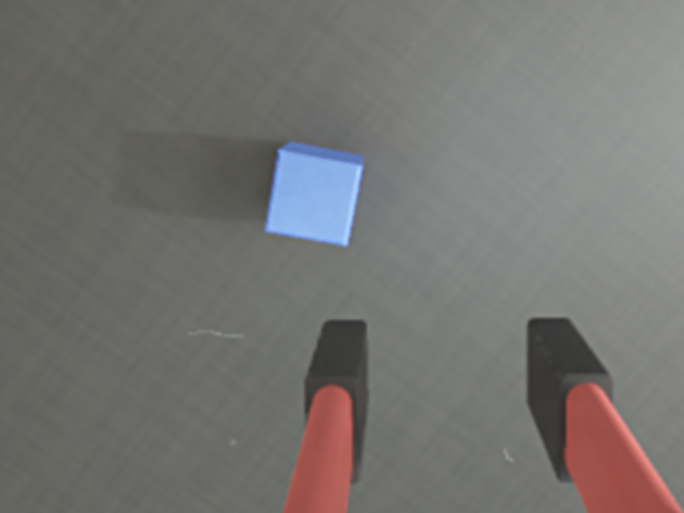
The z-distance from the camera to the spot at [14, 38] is 265 mm.
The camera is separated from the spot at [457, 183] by 271 mm.
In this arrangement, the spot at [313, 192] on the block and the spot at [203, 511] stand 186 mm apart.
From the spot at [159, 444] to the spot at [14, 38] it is 207 mm.
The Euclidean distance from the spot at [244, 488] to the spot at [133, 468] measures 56 mm.
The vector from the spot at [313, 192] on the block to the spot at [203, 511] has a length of 186 mm.
